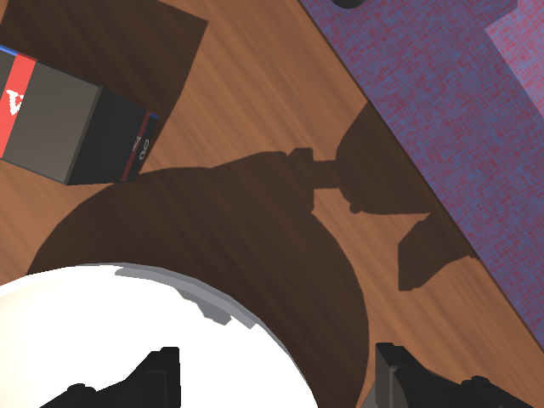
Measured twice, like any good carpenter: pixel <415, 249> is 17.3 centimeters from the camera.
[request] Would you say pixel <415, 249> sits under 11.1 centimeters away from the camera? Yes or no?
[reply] No.
